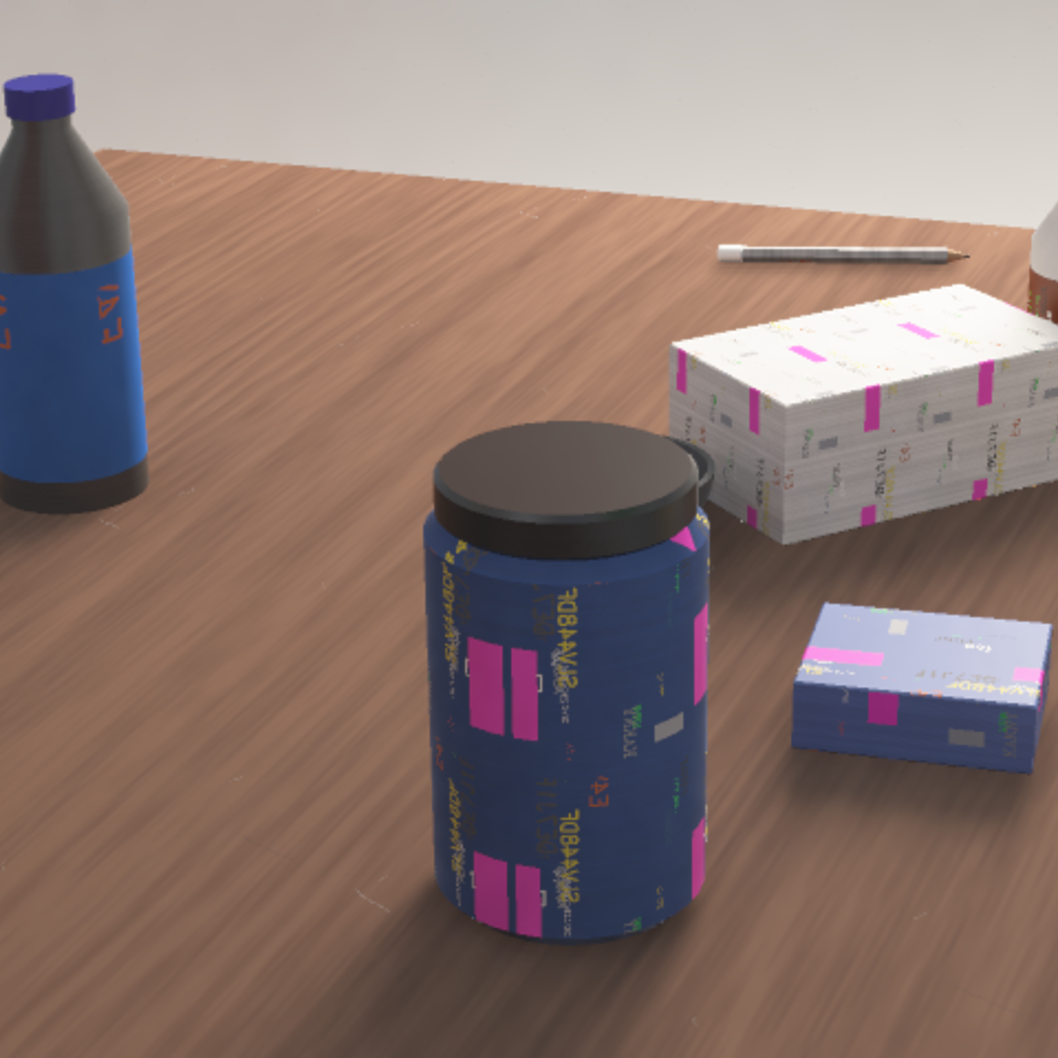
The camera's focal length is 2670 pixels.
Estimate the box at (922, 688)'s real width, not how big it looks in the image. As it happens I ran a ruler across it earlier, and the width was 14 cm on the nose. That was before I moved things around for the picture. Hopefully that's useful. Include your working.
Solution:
Real size = 14.0 cm, as given
So the width is 14.0 cm.
